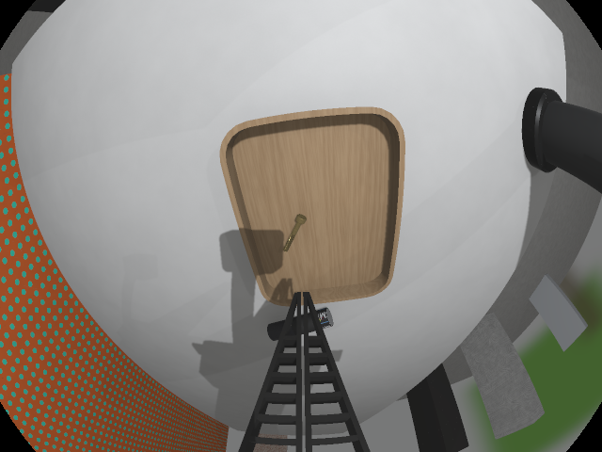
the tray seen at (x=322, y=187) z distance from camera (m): 0.15
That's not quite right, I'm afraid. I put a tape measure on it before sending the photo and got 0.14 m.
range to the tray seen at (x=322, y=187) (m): 0.14
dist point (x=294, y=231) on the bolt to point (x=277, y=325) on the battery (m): 0.11
